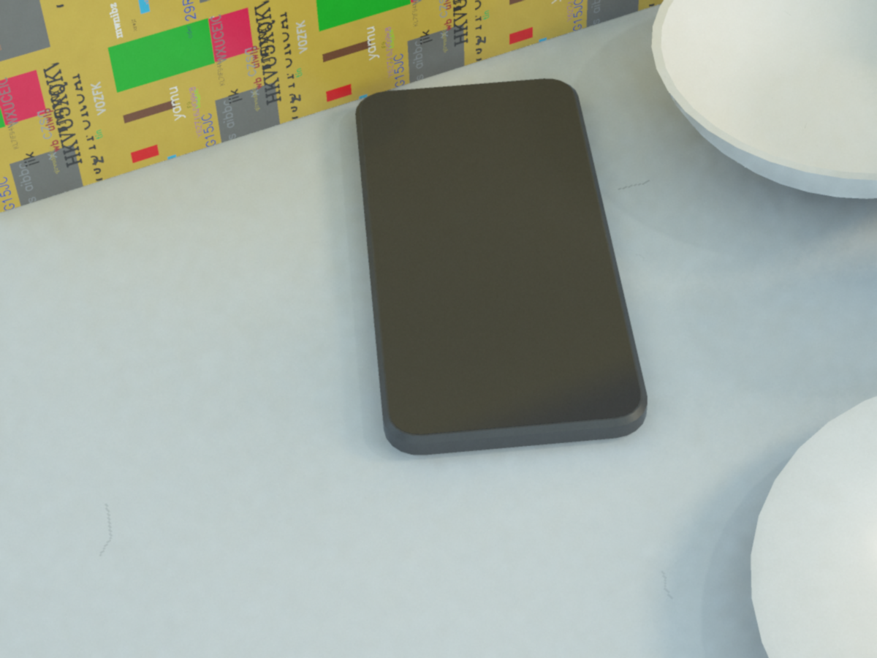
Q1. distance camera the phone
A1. The phone sits about 52.7 centimetres away.

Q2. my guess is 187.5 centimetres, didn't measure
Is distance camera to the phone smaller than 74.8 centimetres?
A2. Yes.

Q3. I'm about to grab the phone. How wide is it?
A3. It's about 7.4 centimetres across.

